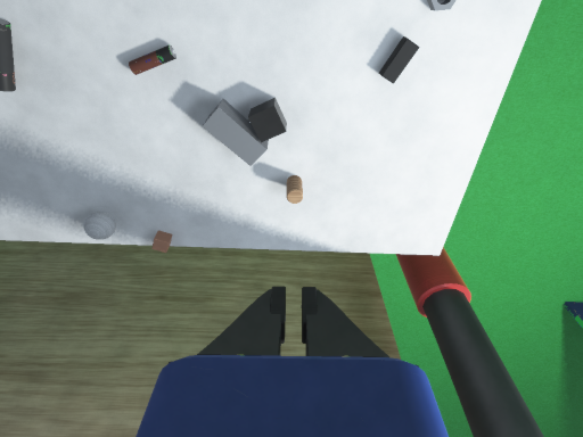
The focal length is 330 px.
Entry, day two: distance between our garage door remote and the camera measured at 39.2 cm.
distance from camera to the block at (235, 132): 38.1 cm.
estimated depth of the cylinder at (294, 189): 41.8 cm.
